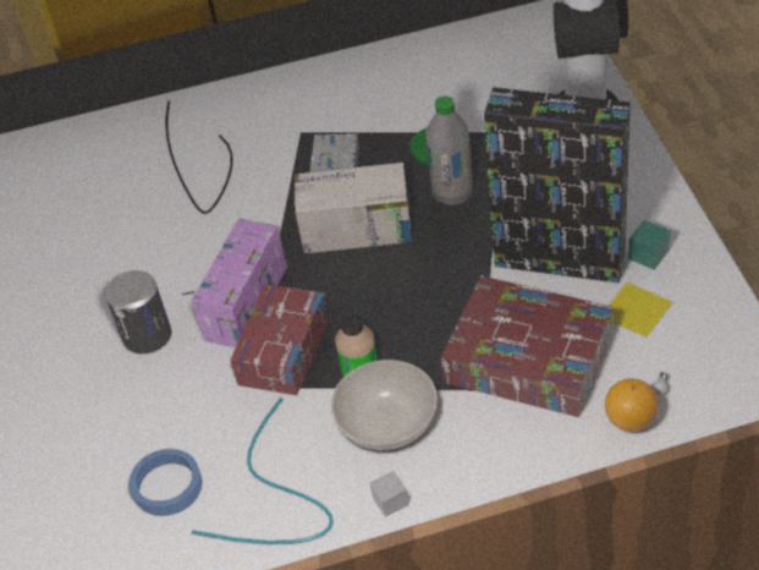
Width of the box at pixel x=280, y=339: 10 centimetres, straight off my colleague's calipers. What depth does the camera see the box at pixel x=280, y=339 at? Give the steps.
True size = 10.0 cm (your figure)
Opposite edges: (245, 324), (313, 353)
Apparent size = sqrt((313 - 245)^2 + (353 - 324)^2) = 74 px
Focal length ≈ 1440 px
Distance from the camera = focal length * true size / apparent size = 1440 * 10.0 / 74 = 194.6 cm
